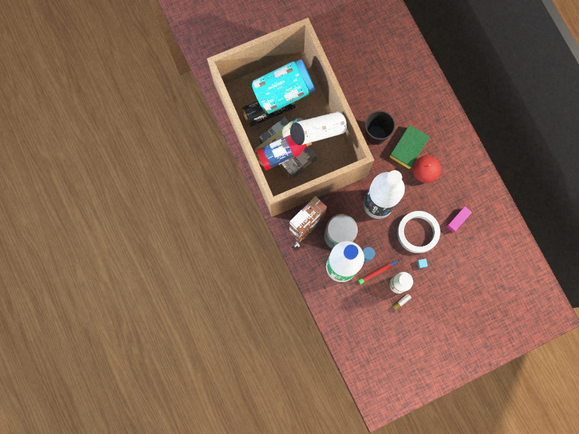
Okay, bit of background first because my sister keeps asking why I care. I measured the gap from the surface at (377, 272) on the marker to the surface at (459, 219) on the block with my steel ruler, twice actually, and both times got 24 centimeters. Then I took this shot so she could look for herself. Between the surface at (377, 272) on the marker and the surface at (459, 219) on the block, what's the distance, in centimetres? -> 24
